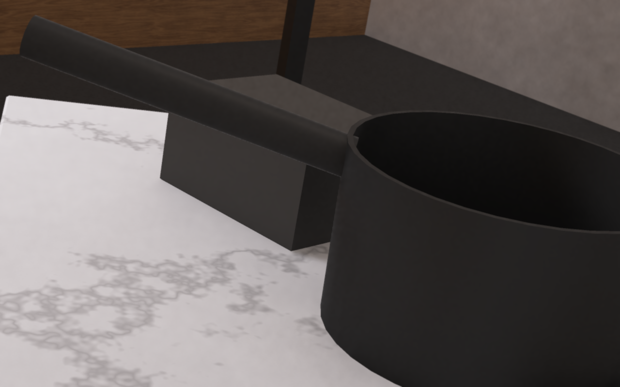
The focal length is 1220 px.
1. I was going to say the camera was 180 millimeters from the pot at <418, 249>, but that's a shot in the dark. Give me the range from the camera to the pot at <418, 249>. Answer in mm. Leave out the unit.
550
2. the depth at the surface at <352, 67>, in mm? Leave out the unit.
3815
